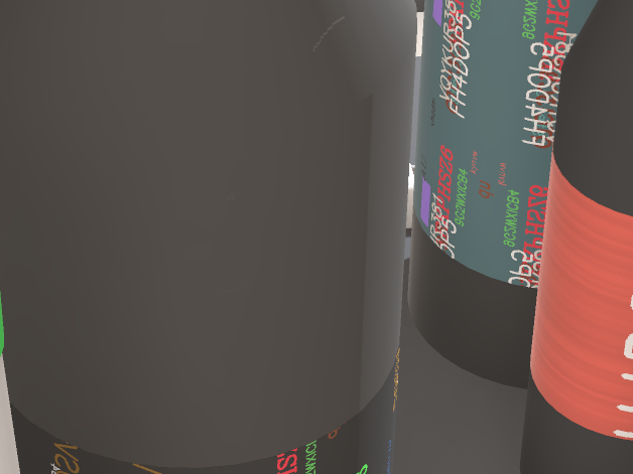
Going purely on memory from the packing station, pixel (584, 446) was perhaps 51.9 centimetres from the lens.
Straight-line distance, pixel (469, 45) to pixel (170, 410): 23.4 centimetres.
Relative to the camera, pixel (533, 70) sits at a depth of 62.4 centimetres.
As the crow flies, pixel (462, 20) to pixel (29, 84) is 25.5 centimetres.
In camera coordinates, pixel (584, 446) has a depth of 62.4 centimetres.
